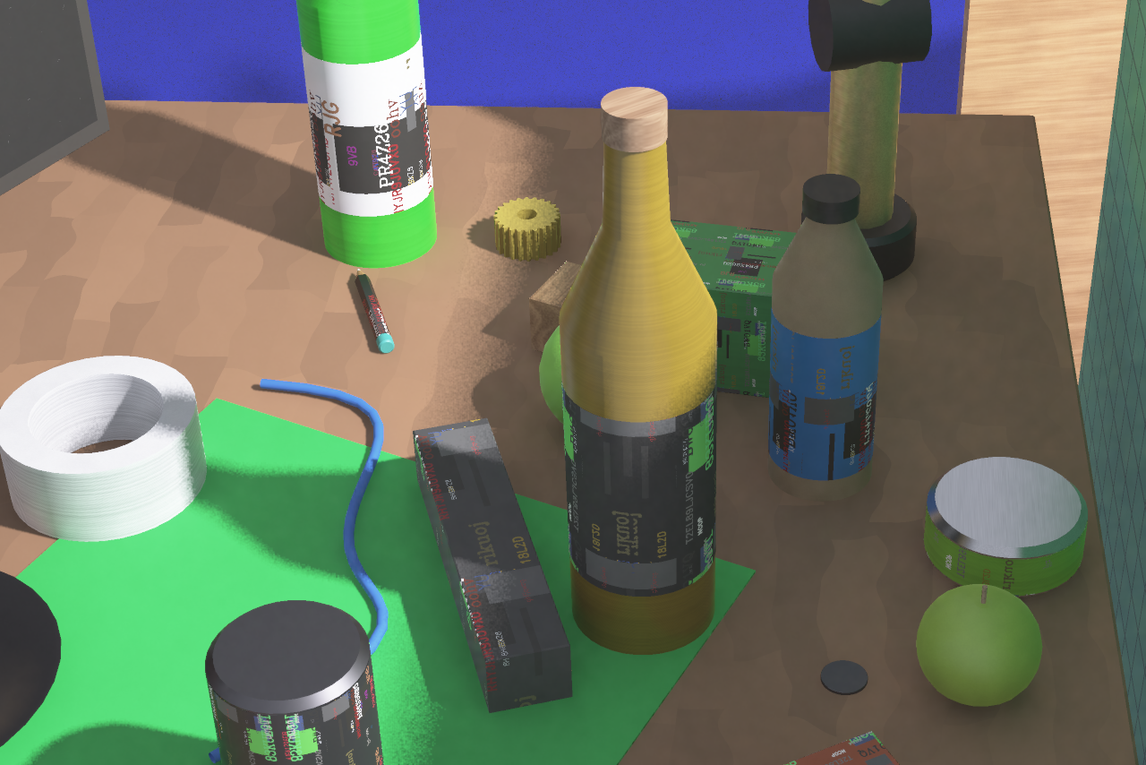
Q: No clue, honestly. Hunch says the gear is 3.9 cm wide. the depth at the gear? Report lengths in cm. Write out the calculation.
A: Real span ~ 4.3 cm
Opposite edges: (494, 230), (559, 227)
Span in pixels = sqrt((559 - 494)**2 + (230 - 227)**2) = 65 px
Focal length ~ 2170 px
Depth = focal length * real span / span in pixels = 2170 * 4.3 / 65 = 143.6 cm
